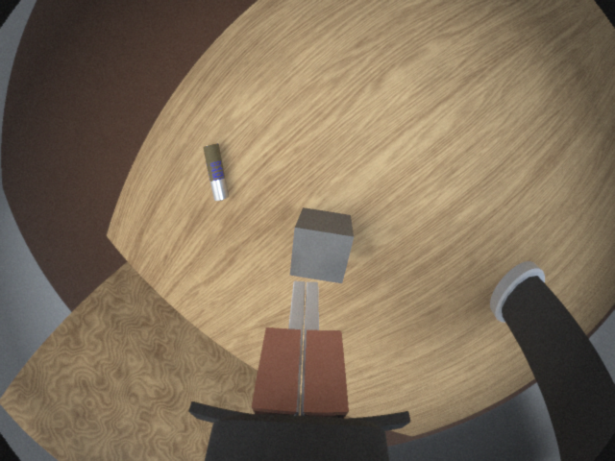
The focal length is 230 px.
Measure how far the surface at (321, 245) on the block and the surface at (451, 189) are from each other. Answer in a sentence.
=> That's roughly 12.9 centimetres.
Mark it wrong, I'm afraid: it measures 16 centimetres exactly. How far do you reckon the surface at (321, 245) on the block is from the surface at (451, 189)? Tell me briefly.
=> According to the information above, 16 centimetres.
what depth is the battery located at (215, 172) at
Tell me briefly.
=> 22.6 centimetres from the camera.
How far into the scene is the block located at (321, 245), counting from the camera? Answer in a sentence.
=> The depth is 20.7 centimetres.
